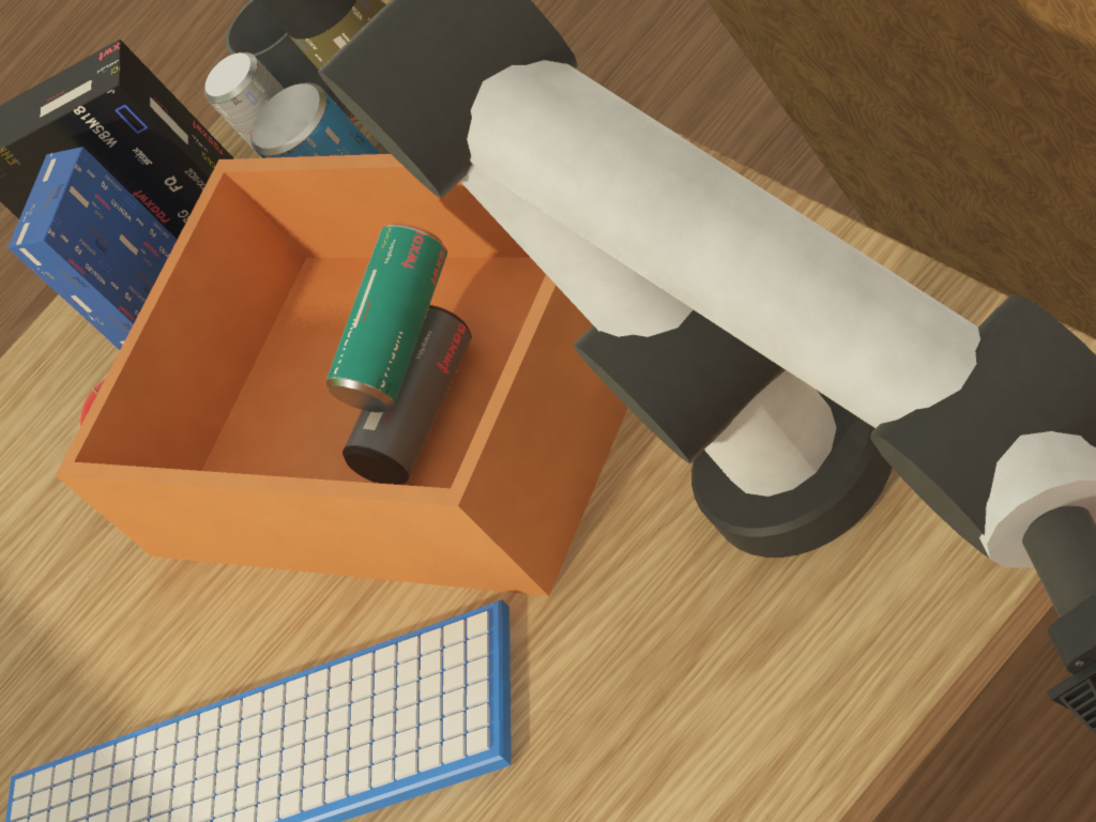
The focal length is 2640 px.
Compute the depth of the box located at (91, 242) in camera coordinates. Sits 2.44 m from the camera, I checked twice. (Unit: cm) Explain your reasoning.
Distance from the camera = 244.0 cm, as given
There's nothing to calculate: the depth is 244.0 cm.
